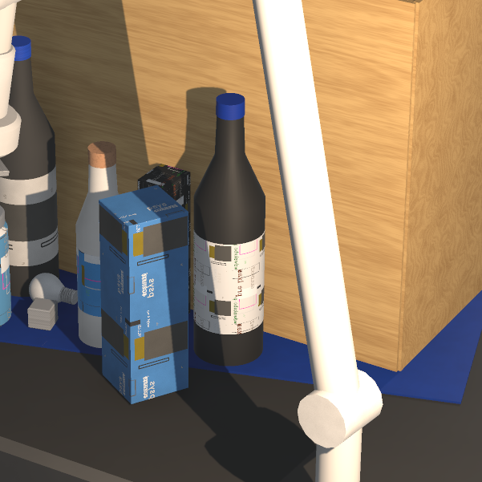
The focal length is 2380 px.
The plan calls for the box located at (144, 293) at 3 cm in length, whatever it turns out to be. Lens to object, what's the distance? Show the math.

True size ≈ 22.6 cm
Opposite edges: (143, 189), (147, 399)
Apparent size = sqrt((147 - 143)^2 + (399 - 189)^2) = 210 px
Depth = focal length * true size / apparent size = 2380 * 22.6 / 210 = 256.1 cm
